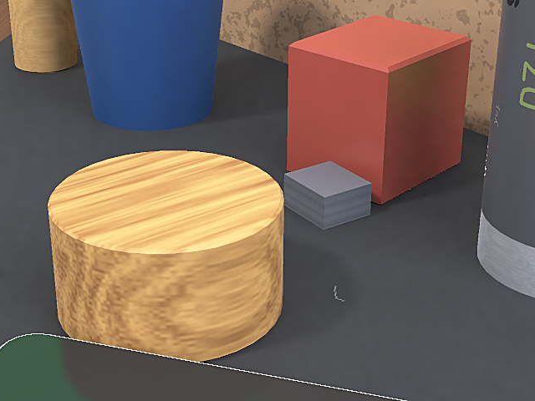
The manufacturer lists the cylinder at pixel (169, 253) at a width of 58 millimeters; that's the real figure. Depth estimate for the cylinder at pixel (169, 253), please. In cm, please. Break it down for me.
Actual size = 5.8 cm (given)
Endpoints: (53, 254), (283, 257)
Apparent size = √((283 − 53)² + (257 − 254)²) = 230 px
Focal length ≈ 1060 px
Distance from the camera = focal length × actual size / apparent size = 1060 × 5.8 / 230 = 26.7 cm
